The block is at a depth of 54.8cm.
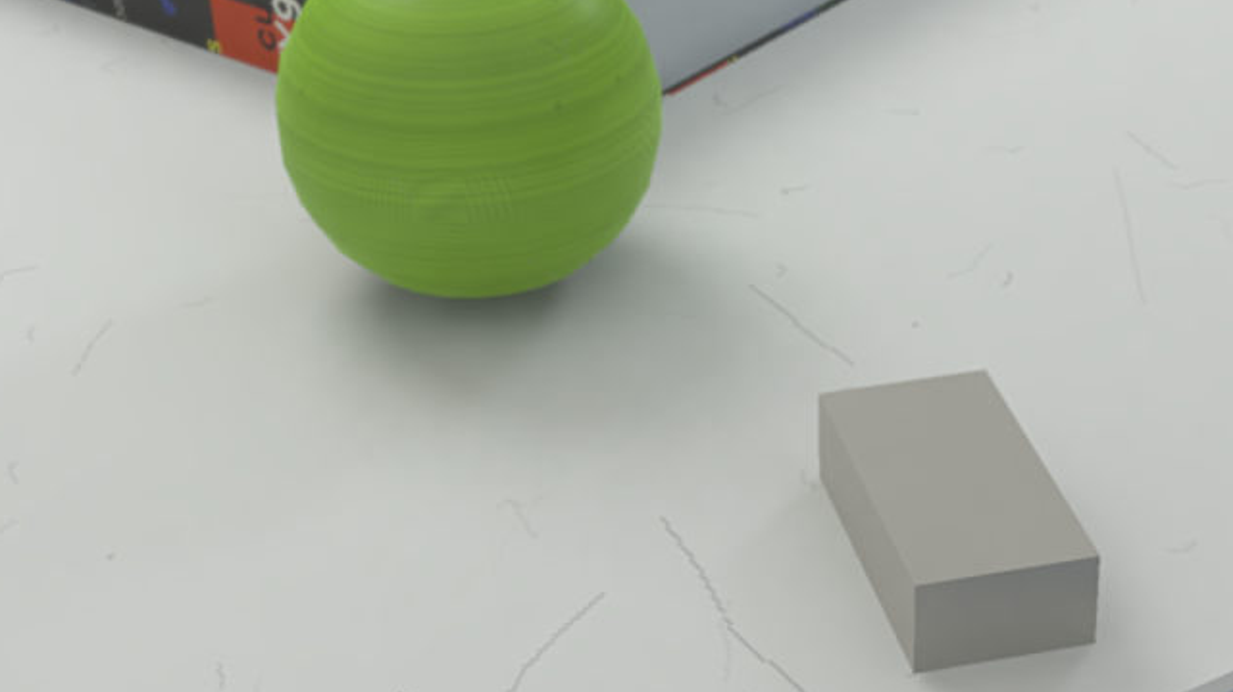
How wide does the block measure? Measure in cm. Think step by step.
Depth: about 54.8 cm (as stated)
Edge pixels: (862, 563), (1050, 473)
Size in pixels = sqrt((1050 - 862)^2 + (563 - 473)^2) = 208 px
Focal length: about 2620 px
Physical size = depth * size in pixels / focal length = 54.8 * 208 / 2620 = 4.4 cm
